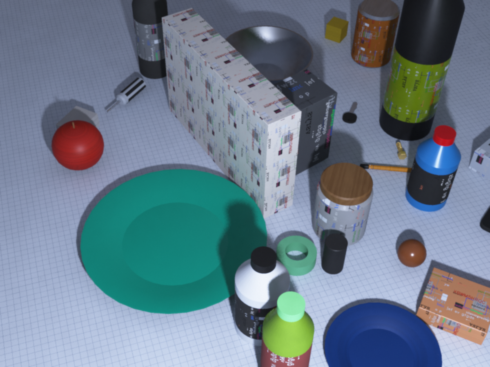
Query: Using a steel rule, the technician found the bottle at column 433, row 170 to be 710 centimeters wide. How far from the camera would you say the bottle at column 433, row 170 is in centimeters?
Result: 96.2 centimeters.
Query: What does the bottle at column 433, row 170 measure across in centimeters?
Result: I think there's been a mix-up: it looks like 6.1 centimeters, not 710 centimeters.
